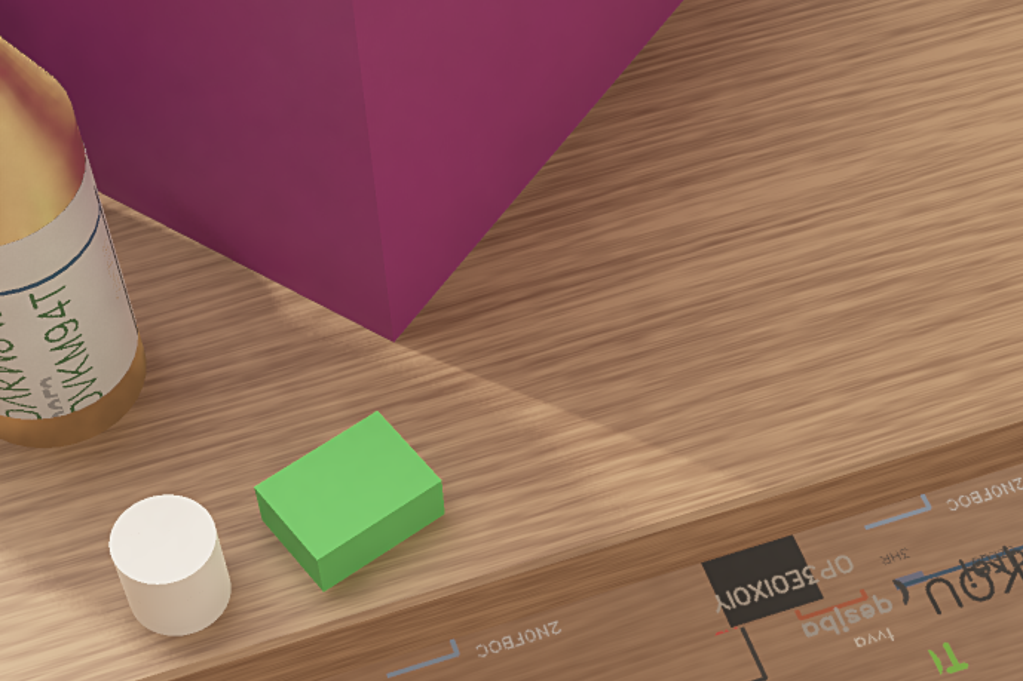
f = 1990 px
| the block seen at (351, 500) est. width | 4.7 cm |
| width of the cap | 2.9 cm |
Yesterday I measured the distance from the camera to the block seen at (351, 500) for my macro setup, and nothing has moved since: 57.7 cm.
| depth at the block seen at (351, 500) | 57.7 cm |
